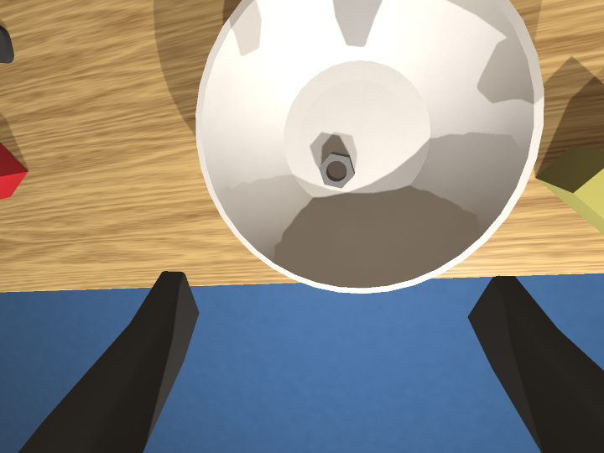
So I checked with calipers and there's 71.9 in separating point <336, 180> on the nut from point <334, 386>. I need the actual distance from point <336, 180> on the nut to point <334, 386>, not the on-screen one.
71.9 in
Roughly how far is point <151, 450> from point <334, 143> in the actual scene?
118.8 in
